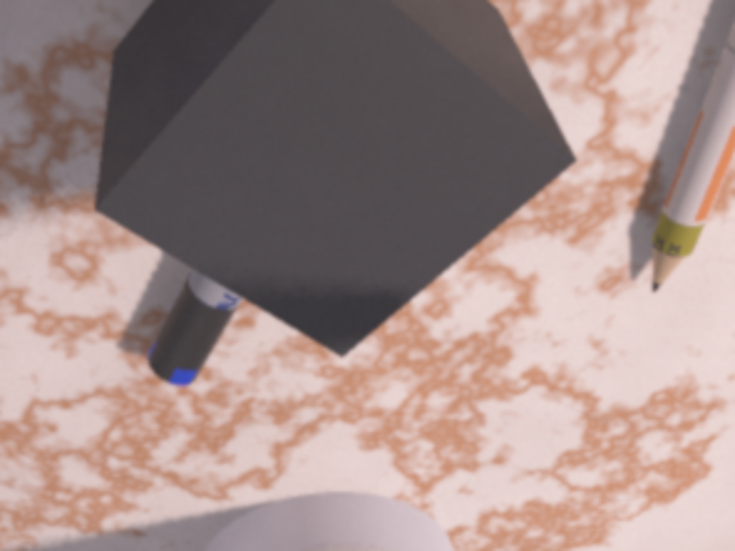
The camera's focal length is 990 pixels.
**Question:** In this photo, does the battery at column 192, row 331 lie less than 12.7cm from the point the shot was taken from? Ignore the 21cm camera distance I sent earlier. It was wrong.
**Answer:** No.

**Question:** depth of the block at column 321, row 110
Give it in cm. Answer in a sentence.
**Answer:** The distance between the lens and the block at column 321, row 110 is 11.5cm.

